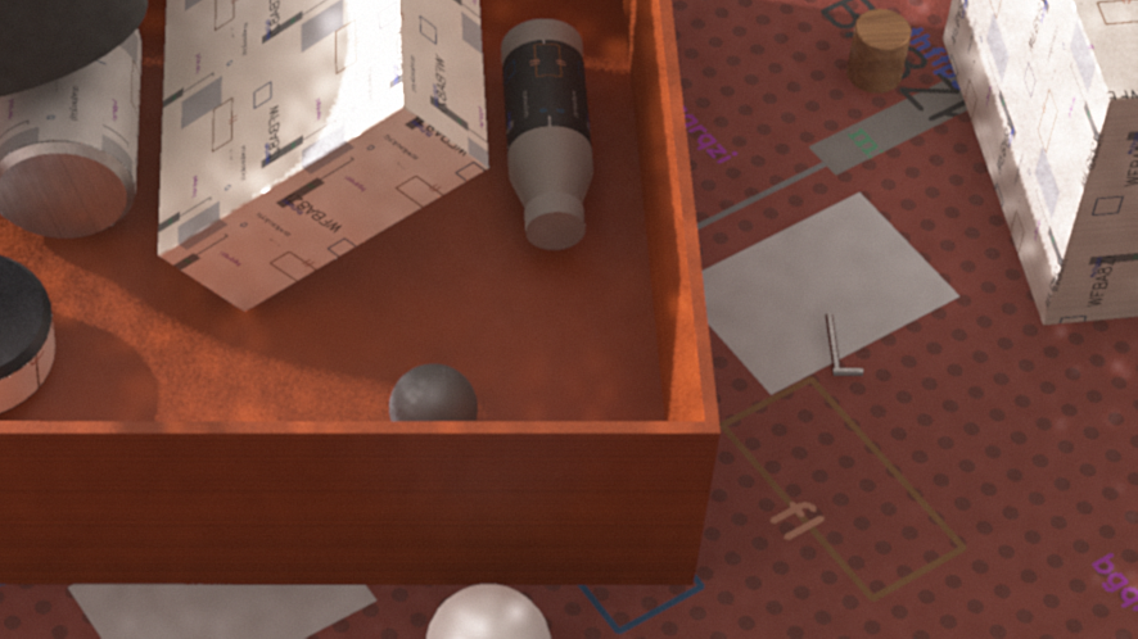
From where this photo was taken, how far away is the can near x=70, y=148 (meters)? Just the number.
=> 1.56
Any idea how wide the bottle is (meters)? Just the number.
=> 0.04
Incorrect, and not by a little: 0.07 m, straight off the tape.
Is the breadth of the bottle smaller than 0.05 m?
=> no
